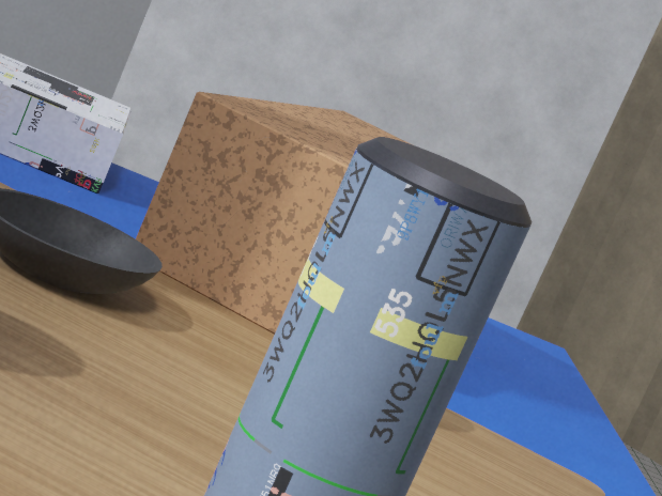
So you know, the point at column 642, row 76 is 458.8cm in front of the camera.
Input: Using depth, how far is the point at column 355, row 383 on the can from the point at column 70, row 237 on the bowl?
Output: 32.9cm
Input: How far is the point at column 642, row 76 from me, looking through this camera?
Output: 458.8cm
